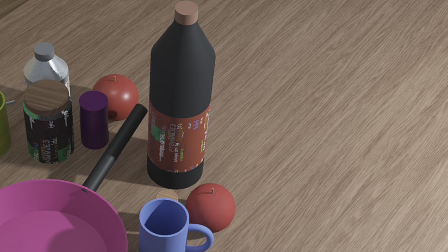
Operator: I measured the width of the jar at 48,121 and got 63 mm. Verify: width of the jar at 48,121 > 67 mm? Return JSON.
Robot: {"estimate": false}
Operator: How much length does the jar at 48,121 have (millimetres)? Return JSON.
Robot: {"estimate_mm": 119}
